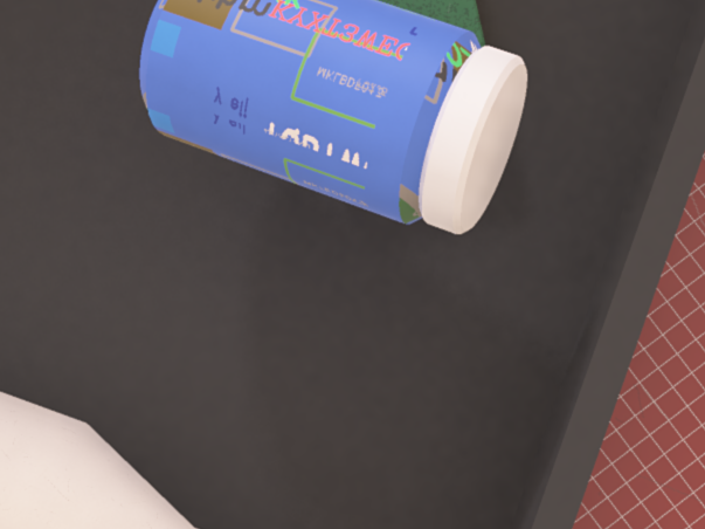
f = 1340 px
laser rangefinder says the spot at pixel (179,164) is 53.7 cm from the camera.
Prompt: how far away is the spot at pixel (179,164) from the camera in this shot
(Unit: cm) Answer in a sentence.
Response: The camera is separated from the spot at pixel (179,164) by 53.7 cm.

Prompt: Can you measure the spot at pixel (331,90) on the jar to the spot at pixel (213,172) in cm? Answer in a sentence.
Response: The straight-line distance between the spot at pixel (331,90) on the jar and the spot at pixel (213,172) is 11.8 cm.

